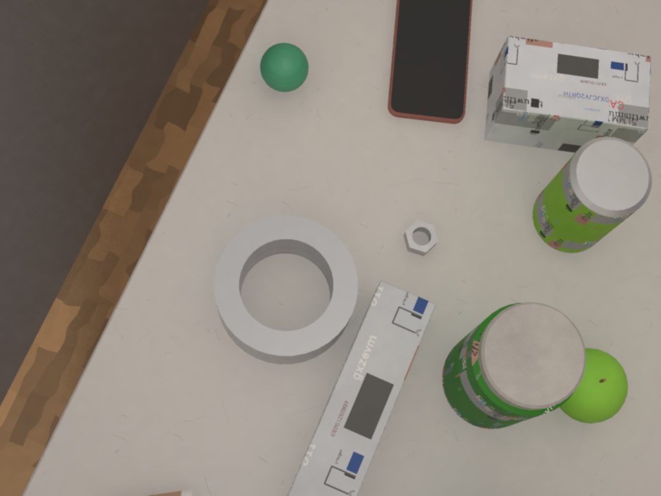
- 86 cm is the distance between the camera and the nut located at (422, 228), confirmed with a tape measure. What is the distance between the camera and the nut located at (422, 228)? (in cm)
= 86
